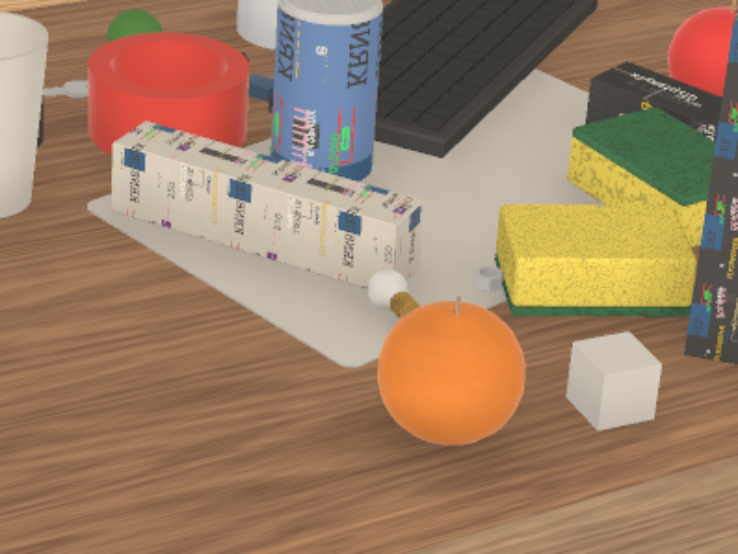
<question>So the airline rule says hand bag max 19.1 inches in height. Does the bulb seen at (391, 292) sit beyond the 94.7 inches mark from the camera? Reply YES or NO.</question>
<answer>NO</answer>
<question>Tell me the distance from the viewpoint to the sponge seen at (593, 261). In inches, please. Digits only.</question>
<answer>51.9</answer>
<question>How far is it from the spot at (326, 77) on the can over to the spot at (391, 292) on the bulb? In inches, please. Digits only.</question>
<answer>6.7</answer>
